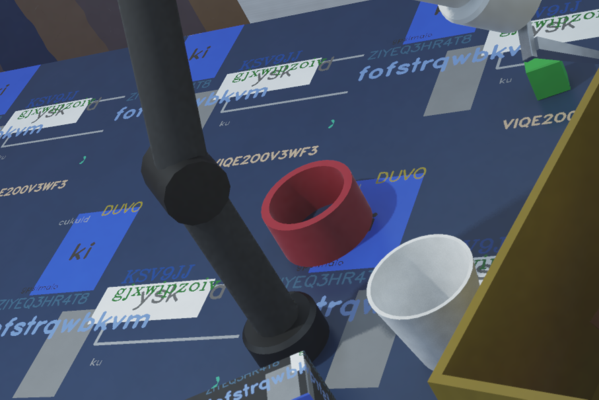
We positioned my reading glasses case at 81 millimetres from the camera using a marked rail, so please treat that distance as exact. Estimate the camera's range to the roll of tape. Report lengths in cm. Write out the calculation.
Actual span ≈ 8.9 cm
Opposite edges: (275, 239), (359, 188)
Span in the image = √((359 - 275)² + (239 - 188)²) = 98 px
Focal length ≈ 1230 px
Depth = focal length × actual span / span in the image = 1230 × 8.9 / 98 = 111.7 cm
